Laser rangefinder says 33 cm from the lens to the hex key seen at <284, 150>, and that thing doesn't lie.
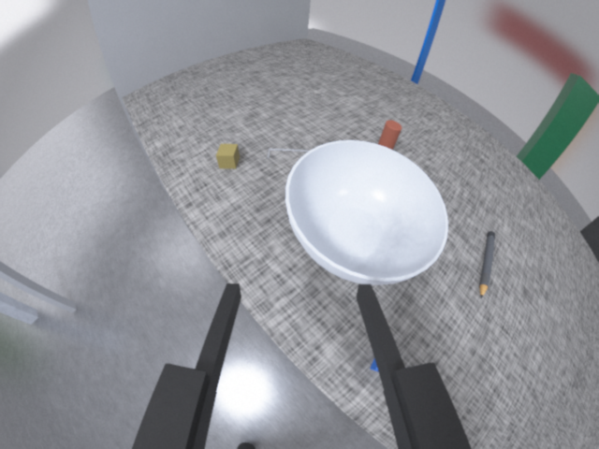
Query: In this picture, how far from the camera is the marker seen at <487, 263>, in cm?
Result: Depth: 23.8 cm.
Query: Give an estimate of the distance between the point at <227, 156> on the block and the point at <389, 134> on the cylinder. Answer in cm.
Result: It comes to 22.2 cm.
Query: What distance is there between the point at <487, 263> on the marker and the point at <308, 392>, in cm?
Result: 86.1 cm
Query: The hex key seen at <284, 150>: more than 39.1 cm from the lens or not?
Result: No
